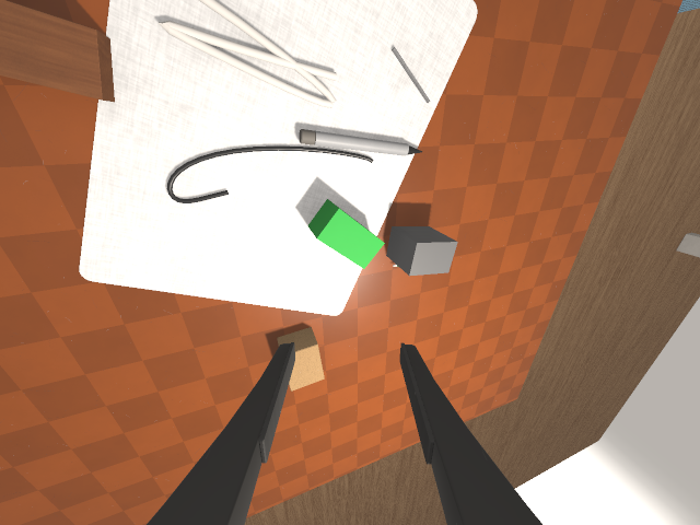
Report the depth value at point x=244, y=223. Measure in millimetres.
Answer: 294 mm
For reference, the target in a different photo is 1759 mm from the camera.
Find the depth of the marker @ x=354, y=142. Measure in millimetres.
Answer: 286 mm
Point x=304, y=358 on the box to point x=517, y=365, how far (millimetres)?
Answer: 582 mm
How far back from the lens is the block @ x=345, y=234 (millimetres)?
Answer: 296 mm
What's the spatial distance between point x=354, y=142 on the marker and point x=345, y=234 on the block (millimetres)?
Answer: 96 mm
